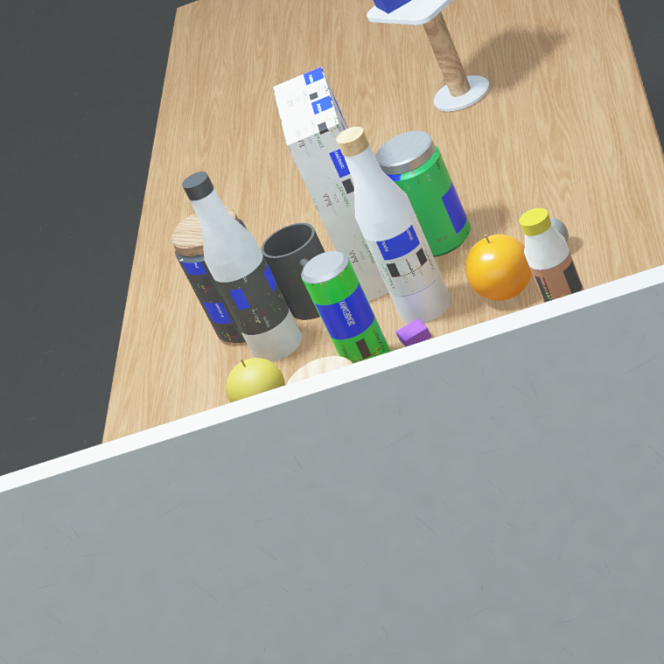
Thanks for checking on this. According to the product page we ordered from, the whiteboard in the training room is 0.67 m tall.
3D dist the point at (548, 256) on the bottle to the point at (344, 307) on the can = 0.22 m
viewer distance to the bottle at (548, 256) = 1.87 m
